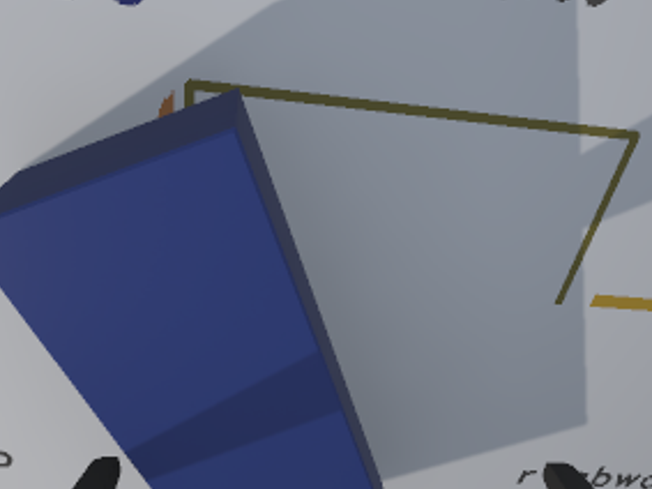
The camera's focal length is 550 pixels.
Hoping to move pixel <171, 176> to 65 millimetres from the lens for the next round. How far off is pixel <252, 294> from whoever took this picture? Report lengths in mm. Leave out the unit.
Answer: 83
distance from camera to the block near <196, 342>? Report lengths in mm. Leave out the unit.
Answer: 86
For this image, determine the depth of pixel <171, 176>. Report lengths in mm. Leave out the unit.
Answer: 74
